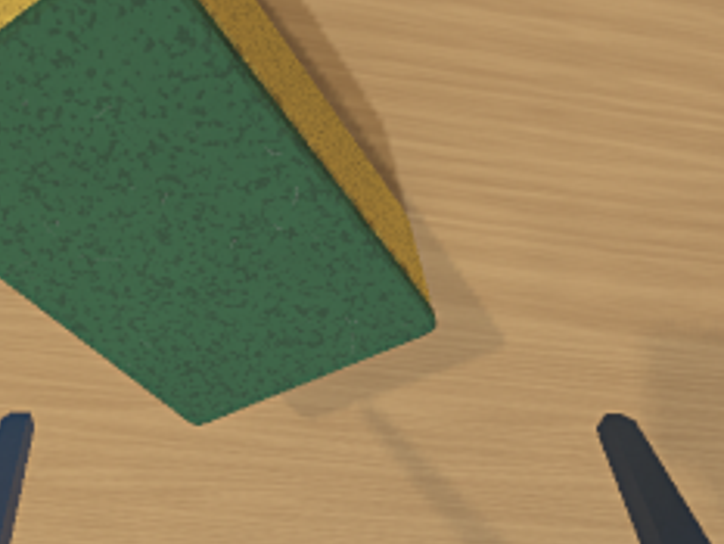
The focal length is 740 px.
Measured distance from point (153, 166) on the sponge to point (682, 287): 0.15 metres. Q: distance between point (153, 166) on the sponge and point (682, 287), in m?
0.15

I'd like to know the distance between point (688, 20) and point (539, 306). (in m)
0.081

